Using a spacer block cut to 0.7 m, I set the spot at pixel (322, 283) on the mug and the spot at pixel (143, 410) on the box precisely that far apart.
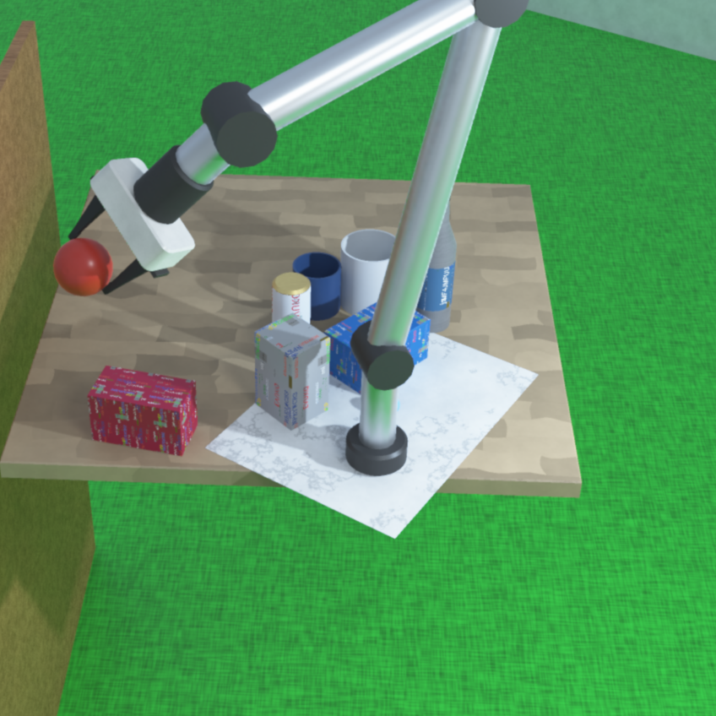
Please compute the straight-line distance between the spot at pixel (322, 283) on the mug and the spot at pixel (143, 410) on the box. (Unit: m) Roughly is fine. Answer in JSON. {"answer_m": 0.7}
